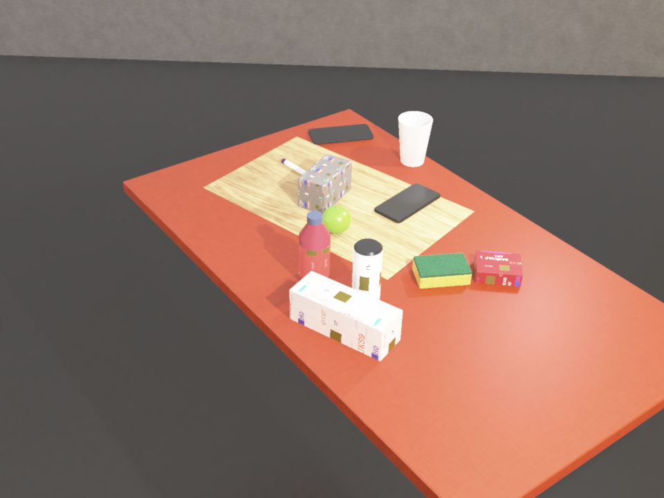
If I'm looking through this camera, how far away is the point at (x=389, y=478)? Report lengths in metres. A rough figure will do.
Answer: The scene depth at the point at (x=389, y=478) is 2.4 meters.
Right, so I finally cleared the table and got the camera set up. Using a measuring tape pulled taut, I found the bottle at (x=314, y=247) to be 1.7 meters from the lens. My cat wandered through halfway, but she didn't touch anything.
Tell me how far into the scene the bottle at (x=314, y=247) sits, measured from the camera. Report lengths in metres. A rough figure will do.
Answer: Relative to the camera, the bottle at (x=314, y=247) sits at a depth of 1.7 meters.
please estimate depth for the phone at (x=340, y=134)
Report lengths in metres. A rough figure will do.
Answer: In camera coordinates, the phone at (x=340, y=134) has a depth of 2.3 meters.
